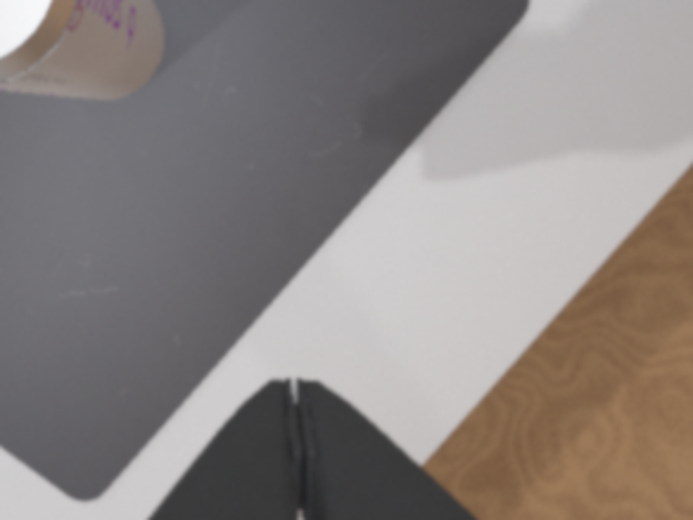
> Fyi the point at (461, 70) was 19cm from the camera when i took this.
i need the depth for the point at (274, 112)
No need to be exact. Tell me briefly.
18cm.
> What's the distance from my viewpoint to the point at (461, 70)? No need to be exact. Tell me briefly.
Using the given value, 19cm.
